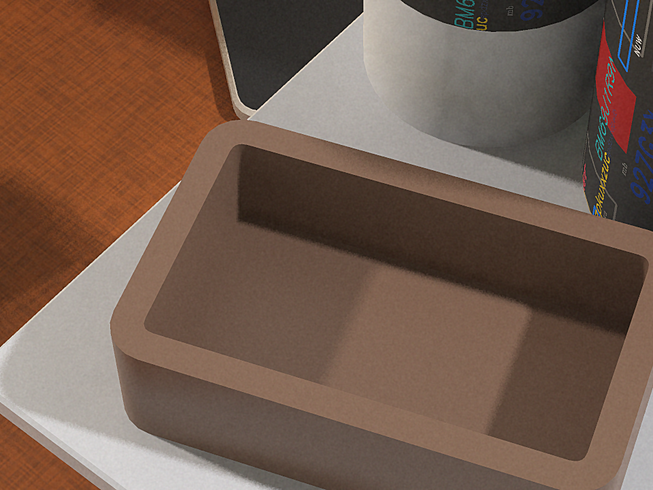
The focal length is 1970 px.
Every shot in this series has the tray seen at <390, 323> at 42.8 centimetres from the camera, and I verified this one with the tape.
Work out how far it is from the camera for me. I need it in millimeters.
428 mm
